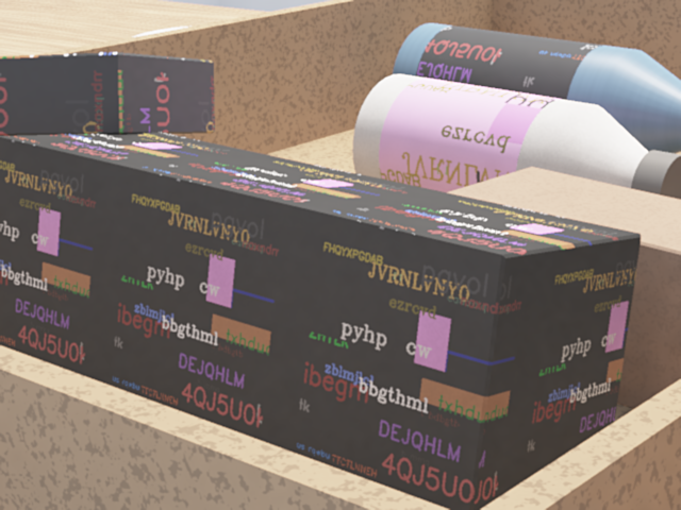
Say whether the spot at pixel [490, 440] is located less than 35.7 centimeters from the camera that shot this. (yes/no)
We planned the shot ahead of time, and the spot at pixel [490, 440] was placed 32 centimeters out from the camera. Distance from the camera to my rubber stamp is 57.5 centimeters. yes
